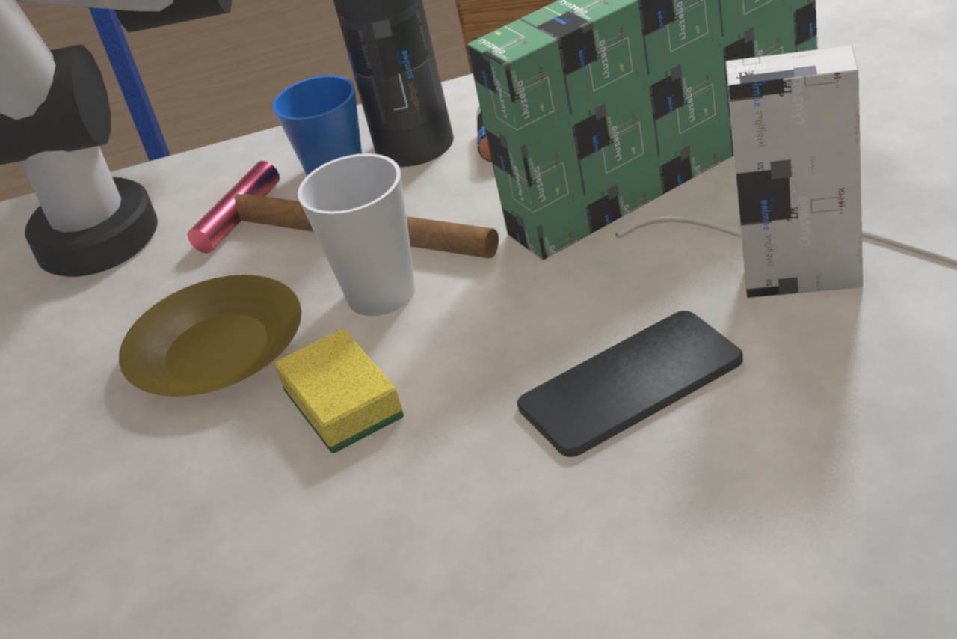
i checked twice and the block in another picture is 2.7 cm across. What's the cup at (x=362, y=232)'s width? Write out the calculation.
Depth: about 107.1 cm
Opposite edges: (324, 254), (405, 215)
Apparent size = sqrt((405 - 324)^2 + (254 - 215)^2) = 90 px
Focal length: about 1380 px
True size = depth * apparent size / focal length = 107.1 * 90 / 1380 = 7.0 cm
